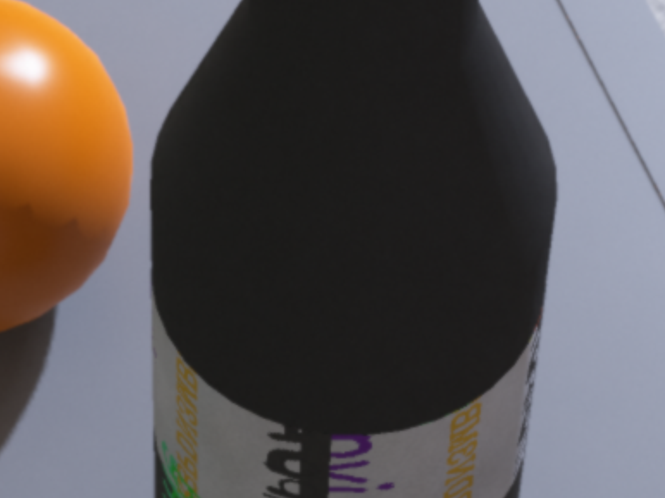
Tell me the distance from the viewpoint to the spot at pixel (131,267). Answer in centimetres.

In camera coordinates, the spot at pixel (131,267) has a depth of 72.2 centimetres.

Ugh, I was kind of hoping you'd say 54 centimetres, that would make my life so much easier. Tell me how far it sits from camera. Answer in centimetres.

In camera coordinates, the spot at pixel (131,267) has a depth of 72.2 centimetres.

